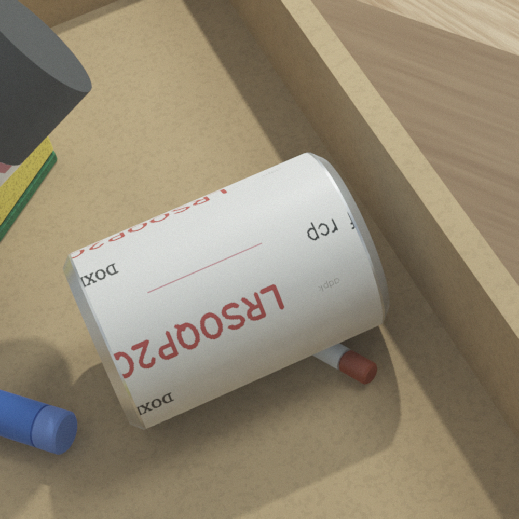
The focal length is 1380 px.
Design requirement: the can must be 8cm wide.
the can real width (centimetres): 7
